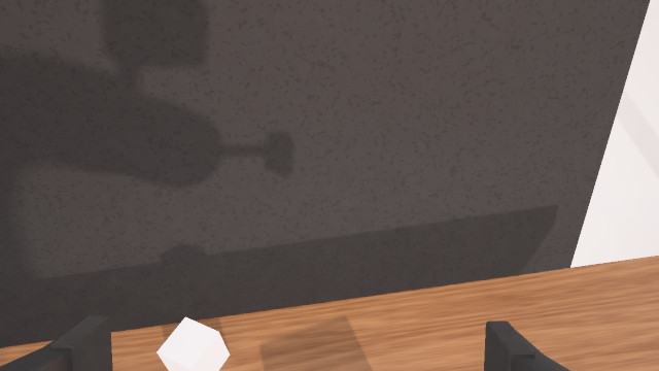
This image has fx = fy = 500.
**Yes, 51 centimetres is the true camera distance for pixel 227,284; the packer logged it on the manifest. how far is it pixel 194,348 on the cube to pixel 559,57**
It comes to 32.7 centimetres.

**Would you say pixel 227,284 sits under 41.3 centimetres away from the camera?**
No.

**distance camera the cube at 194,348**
The depth is 30.2 centimetres.

